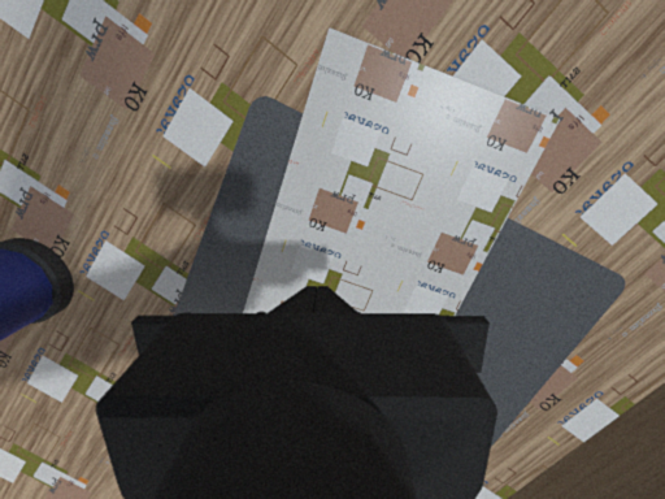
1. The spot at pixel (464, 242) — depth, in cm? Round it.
32 cm.
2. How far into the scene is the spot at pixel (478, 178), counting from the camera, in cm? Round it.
30 cm.
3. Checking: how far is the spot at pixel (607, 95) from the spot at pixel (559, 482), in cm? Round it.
156 cm.
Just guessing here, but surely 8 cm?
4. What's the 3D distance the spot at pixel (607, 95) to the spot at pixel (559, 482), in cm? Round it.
156 cm.
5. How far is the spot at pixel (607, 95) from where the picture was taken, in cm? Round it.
28 cm.
